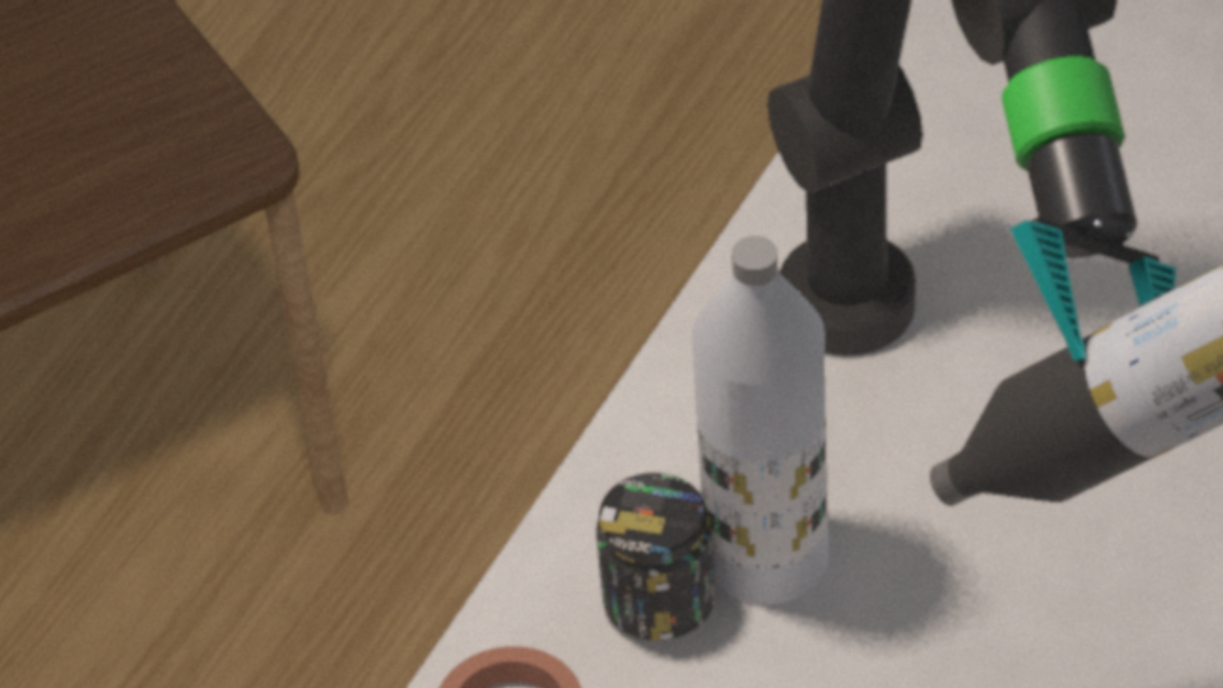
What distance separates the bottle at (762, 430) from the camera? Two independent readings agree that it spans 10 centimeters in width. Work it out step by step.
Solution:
Real size ≈ 10.0 cm (from the question)
Edge pixels: (696, 421), (825, 418)
Size in the image = sqrt((825 - 696)^2 + (421 - 418)^2) = 129 px
Focal length ≈ 3810 px
Depth = focal length * real size / size in the image = 3810 * 10.0 / 129 = 295.3 cm
